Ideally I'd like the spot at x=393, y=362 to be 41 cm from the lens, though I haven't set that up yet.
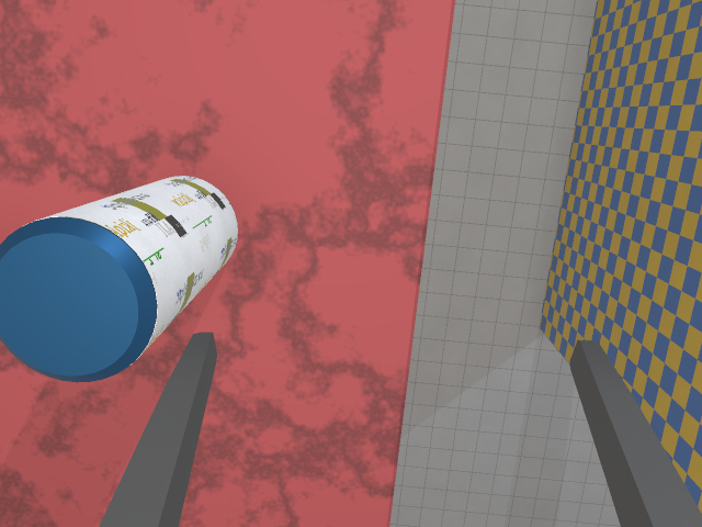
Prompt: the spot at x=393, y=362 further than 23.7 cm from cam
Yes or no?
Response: Yes.

